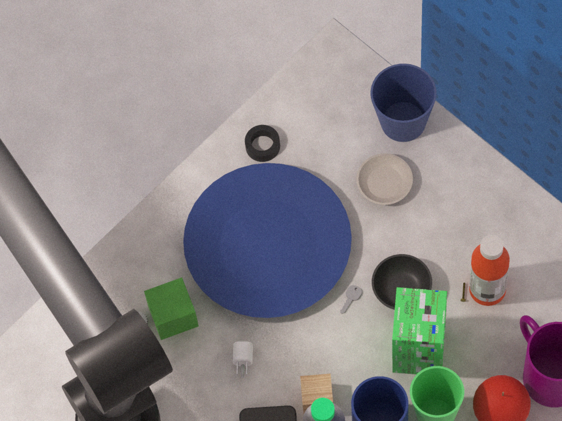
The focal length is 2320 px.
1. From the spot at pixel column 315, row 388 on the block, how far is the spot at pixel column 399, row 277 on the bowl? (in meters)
0.2
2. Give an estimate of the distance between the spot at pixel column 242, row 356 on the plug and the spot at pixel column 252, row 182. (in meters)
0.3
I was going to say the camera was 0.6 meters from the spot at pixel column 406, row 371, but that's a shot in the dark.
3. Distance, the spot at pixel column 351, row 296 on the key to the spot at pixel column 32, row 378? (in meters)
0.4
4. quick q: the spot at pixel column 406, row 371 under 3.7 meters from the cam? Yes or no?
Yes
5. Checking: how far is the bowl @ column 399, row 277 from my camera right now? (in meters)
3.2
